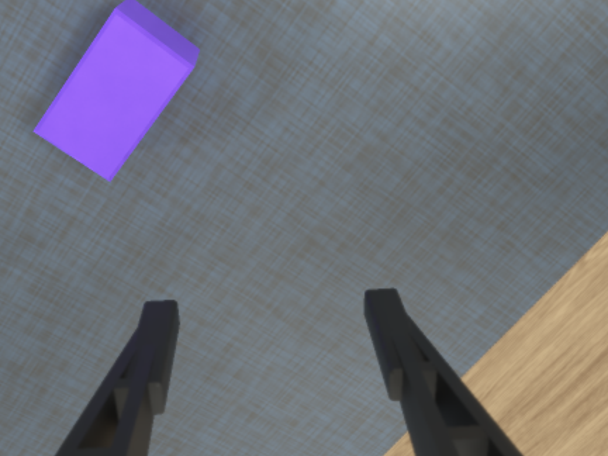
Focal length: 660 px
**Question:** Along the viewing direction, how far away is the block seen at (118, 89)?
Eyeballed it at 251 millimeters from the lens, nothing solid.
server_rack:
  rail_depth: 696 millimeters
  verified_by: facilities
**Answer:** Close to 216 millimeters.

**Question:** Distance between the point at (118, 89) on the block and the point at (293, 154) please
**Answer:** Looks like 77 millimeters.

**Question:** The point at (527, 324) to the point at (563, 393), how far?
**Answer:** About 184 millimeters, straight-line.

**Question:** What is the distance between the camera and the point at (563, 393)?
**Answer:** Roughly 1264 millimeters from the viewpoint.

